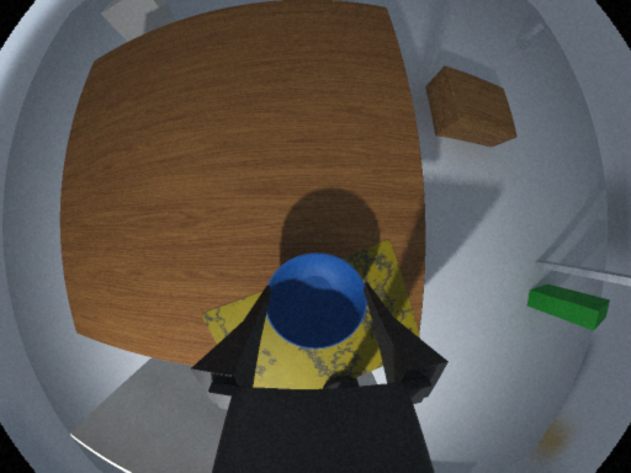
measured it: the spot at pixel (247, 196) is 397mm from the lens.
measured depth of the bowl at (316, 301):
407mm
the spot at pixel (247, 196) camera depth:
397mm
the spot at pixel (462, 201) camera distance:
1051mm
